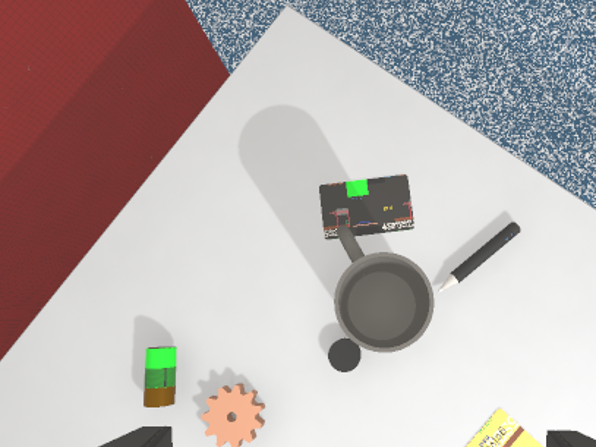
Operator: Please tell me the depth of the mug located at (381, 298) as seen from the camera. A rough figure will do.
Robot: approx. 16 inches
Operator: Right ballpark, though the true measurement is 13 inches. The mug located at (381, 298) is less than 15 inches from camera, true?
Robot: yes
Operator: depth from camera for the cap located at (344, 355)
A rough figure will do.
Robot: approx. 13 inches
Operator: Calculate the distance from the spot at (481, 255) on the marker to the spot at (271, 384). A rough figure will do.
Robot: approx. 7 inches
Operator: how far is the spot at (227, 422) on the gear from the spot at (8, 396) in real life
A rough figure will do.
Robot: approx. 7 inches
